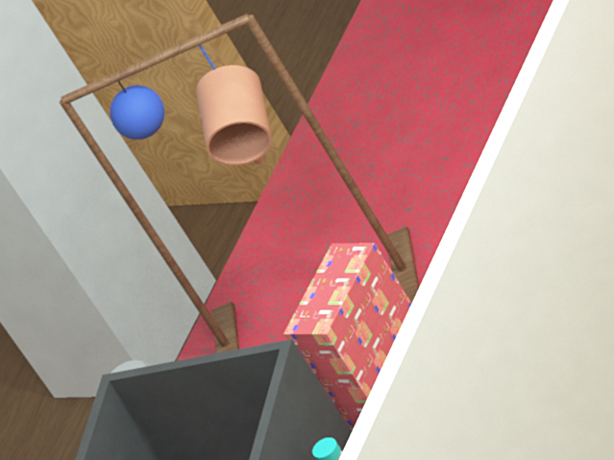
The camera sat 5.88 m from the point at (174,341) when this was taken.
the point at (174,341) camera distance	5.88 m.
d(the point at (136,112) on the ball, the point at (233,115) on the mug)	0.13 m.
